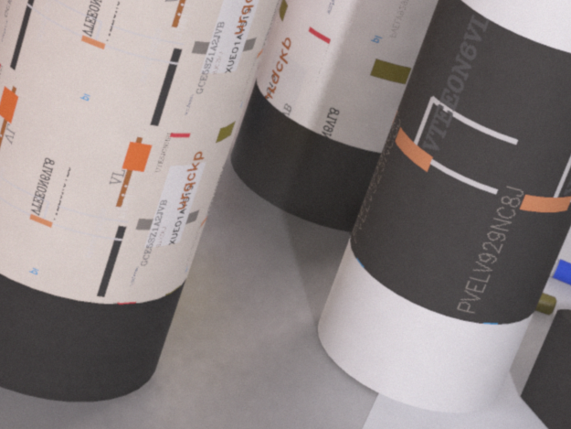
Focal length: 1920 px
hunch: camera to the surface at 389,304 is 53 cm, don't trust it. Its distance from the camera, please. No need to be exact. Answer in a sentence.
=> I'd say 71 cm.
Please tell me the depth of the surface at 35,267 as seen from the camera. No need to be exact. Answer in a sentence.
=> It's roughly 63 cm from the lens.
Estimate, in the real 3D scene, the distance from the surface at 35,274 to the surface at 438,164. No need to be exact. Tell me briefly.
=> Estimated: 15 cm.
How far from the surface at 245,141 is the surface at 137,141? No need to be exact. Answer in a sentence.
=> It's about 24 cm.
